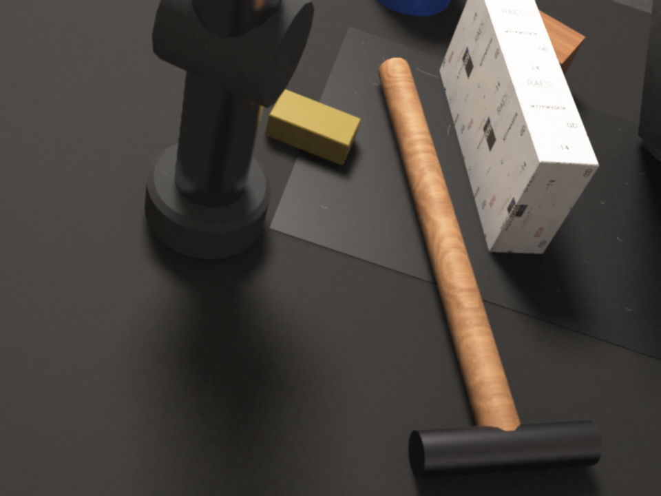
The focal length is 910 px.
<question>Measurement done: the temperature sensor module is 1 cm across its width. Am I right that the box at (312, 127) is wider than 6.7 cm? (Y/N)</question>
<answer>N</answer>
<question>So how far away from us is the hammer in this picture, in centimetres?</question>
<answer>56.2 cm</answer>
